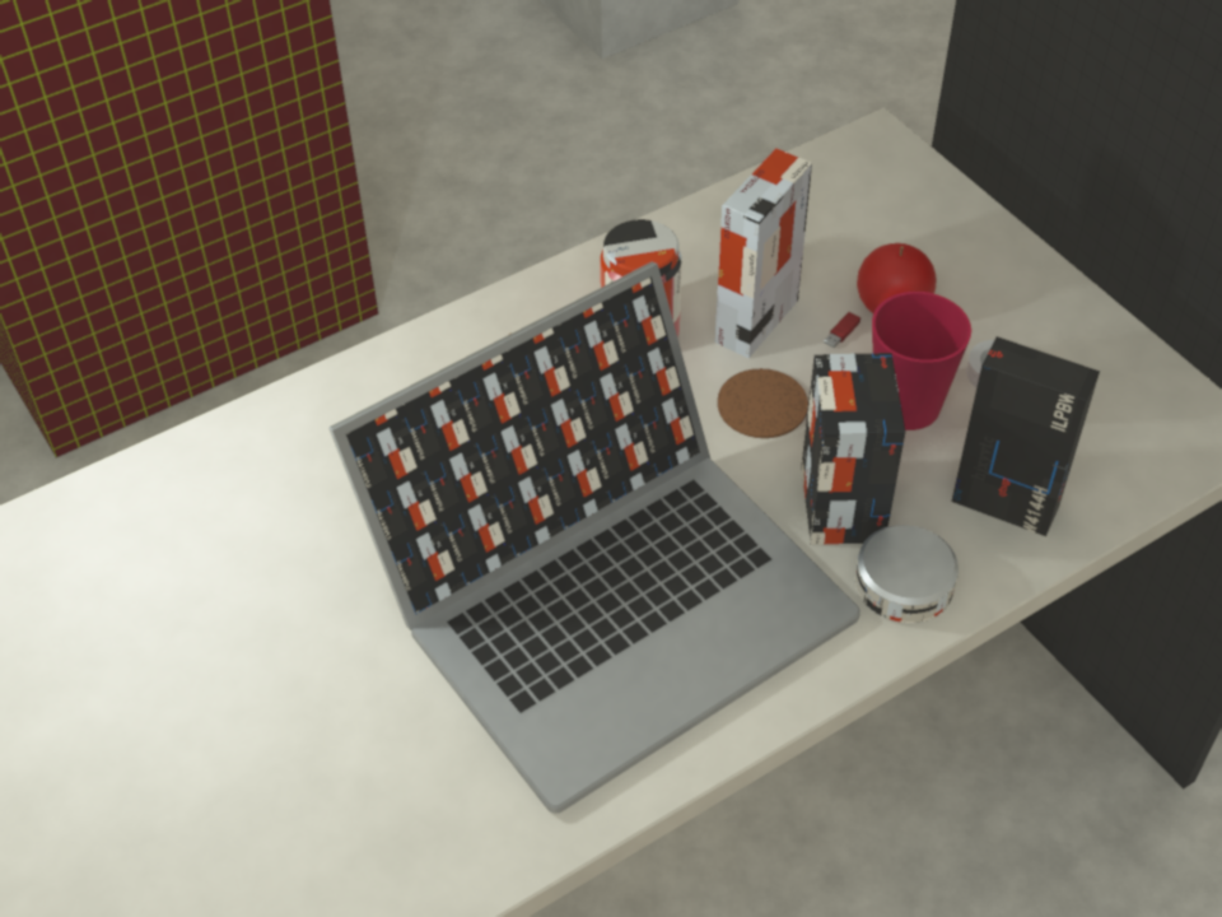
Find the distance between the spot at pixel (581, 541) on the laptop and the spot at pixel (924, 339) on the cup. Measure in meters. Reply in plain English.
Measured point to point, the spot at pixel (581, 541) on the laptop and the spot at pixel (924, 339) on the cup are 0.38 m apart.
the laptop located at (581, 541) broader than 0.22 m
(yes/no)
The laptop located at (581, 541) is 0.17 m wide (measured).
No.
